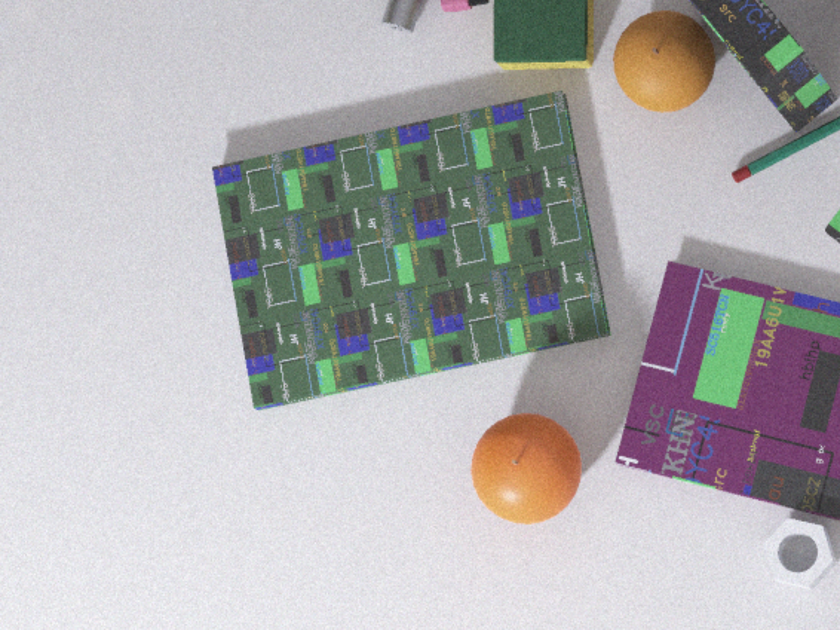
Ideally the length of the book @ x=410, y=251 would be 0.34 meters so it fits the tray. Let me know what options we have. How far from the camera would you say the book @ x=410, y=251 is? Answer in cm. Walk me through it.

Real size ≈ 23.0 cm
Edge pixels: (233, 288), (587, 212)
Apparent size = √((587 − 233)² + (288 − 212)²) = 362 px
Focal length ≈ 4910 px
Distance from the camera = focal length × real size / apparent size = 4910 × 23.0 / 362 = 312.0 cm
